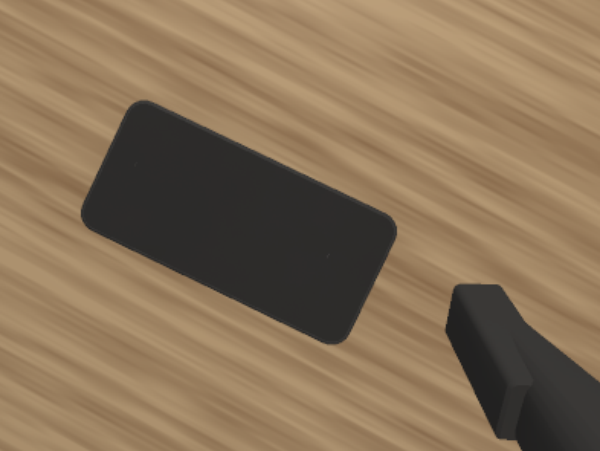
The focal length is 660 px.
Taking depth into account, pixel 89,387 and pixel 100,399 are 9 mm apart.
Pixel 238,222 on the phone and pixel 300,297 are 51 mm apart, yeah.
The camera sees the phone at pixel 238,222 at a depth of 349 mm.
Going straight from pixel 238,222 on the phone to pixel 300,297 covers 51 mm.
